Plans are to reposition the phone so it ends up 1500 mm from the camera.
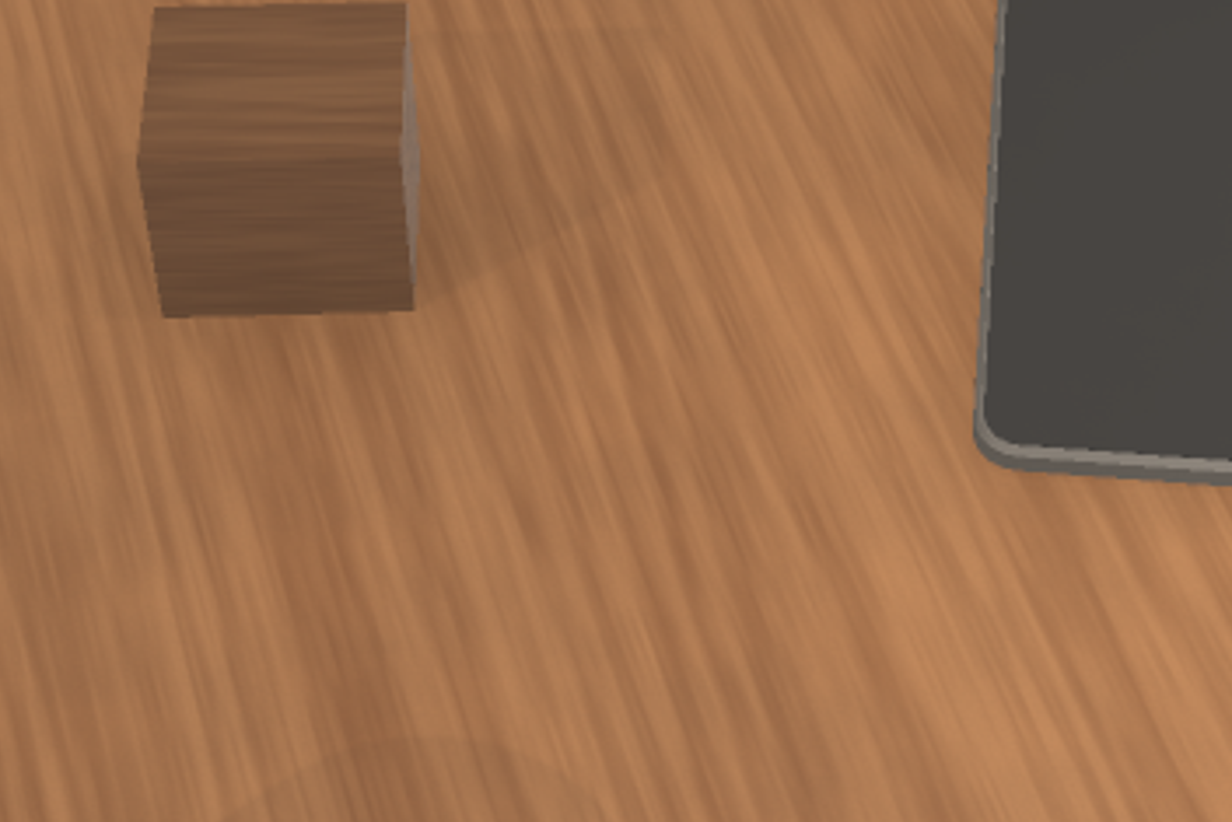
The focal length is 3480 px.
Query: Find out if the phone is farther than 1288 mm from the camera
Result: No.
